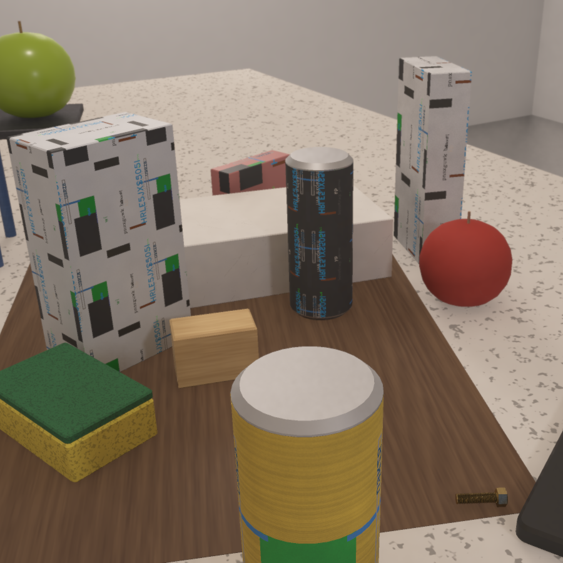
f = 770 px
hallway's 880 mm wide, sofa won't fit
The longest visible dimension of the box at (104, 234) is 179 mm.
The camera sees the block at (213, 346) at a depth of 536 mm.
